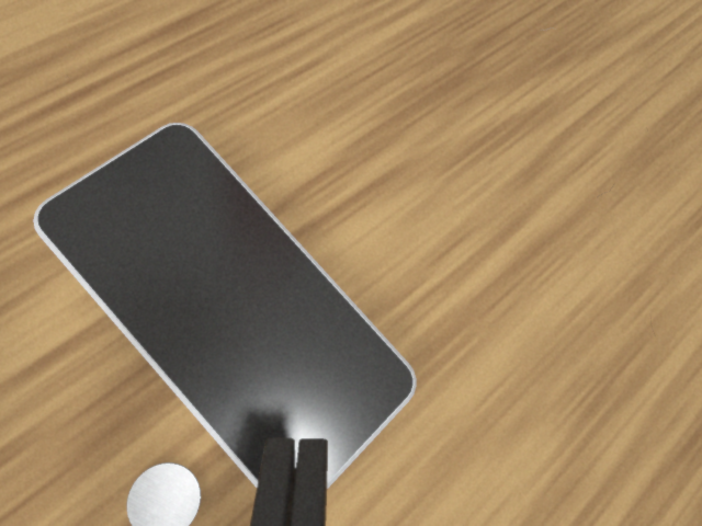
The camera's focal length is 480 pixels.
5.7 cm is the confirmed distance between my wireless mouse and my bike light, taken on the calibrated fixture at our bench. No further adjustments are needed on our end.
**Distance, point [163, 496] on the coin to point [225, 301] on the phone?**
7.2 cm

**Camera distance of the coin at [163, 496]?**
16.8 cm

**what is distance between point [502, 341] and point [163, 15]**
21.6 cm

